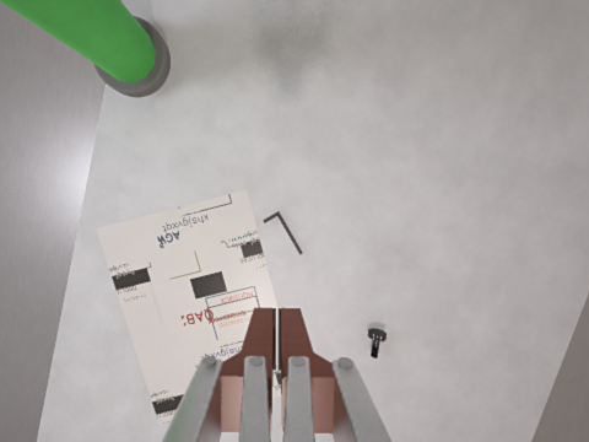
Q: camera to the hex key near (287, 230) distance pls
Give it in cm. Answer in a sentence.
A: The camera is separated from the hex key near (287, 230) by 39.8 centimetres.
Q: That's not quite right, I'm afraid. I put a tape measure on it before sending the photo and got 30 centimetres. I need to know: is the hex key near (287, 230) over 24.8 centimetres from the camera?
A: yes
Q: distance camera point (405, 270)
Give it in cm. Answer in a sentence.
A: Point (405, 270) is at a depth of 31.7 centimetres.
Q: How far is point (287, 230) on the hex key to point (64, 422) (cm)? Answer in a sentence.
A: Measured point to point, point (287, 230) on the hex key and point (64, 422) are 32.3 centimetres apart.
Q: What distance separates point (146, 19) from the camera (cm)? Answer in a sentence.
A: Point (146, 19) sits 27.1 centimetres from the camera.
